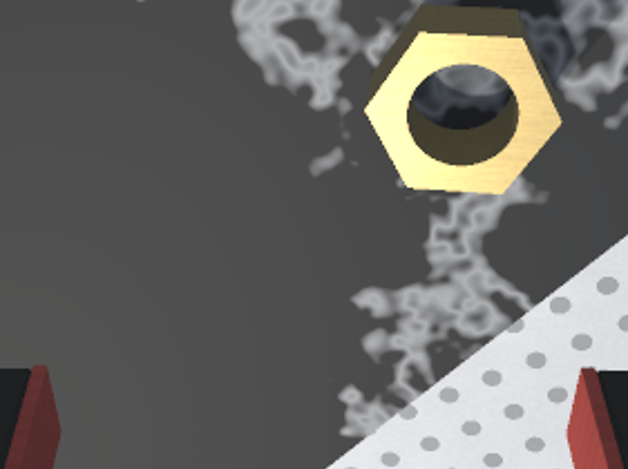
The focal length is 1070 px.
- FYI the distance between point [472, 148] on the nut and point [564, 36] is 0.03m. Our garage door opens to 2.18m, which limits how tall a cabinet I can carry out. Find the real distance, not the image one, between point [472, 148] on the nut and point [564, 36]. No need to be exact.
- Straight line: 0.03m.
